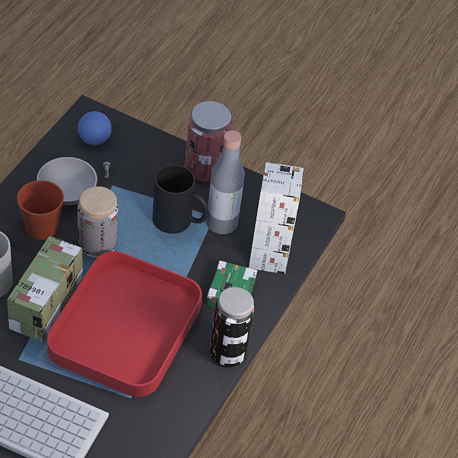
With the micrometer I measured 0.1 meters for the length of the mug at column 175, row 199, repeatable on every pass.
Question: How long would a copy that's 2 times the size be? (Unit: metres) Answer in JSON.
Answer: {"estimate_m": 0.2}

